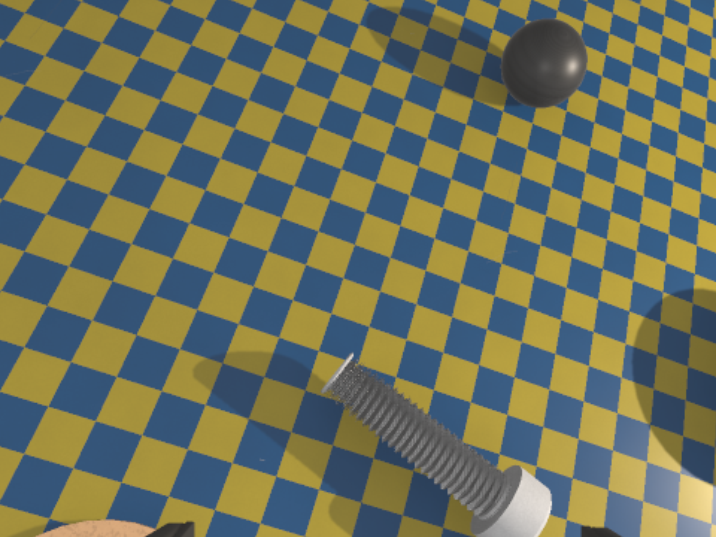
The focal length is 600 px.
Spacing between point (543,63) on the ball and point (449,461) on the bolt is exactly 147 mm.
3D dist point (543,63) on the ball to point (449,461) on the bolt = 147 mm
